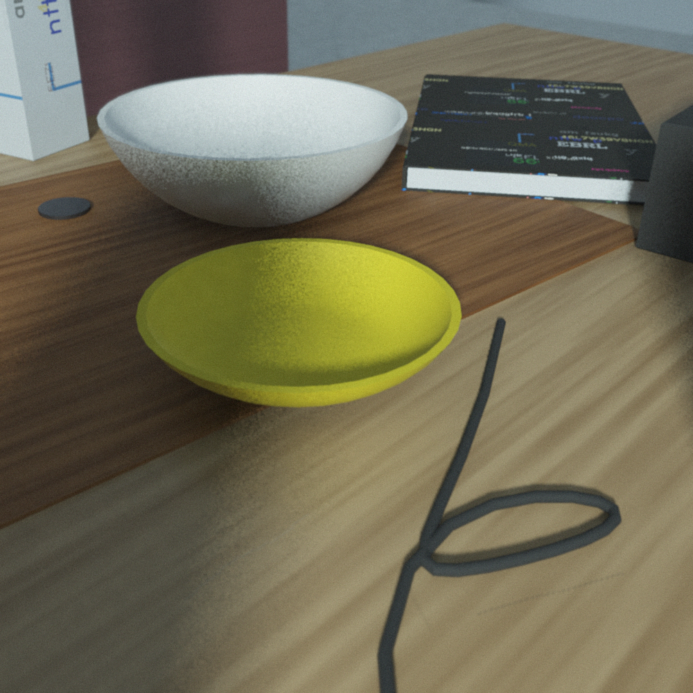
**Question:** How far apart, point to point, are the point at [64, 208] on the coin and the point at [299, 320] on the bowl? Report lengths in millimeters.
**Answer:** Around 151 mm, point to point.

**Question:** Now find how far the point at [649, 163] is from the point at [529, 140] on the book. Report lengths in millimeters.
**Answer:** Roughly 63 mm in a straight line.

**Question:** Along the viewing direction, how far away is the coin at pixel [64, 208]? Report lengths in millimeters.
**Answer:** Maybe 382 mm.

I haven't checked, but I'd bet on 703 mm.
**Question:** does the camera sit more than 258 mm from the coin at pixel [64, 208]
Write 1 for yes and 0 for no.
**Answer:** 1

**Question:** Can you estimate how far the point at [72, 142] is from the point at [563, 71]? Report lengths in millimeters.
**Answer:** Roughly 367 mm in a straight line.

